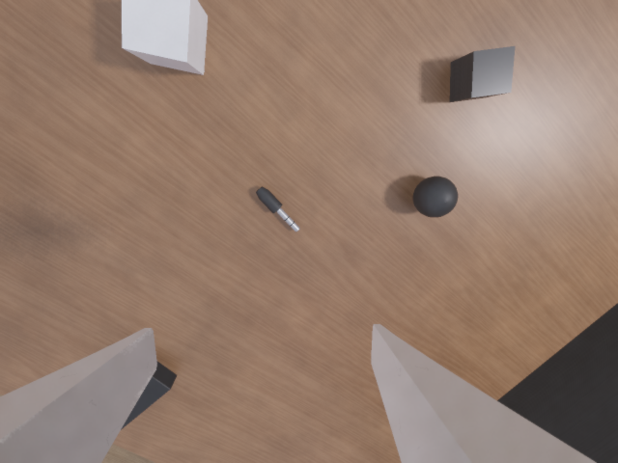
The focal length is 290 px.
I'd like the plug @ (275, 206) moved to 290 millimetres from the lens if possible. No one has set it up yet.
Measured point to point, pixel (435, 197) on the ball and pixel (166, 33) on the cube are 245 millimetres apart.
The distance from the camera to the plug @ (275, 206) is 274 millimetres.
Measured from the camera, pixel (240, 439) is 381 millimetres away.
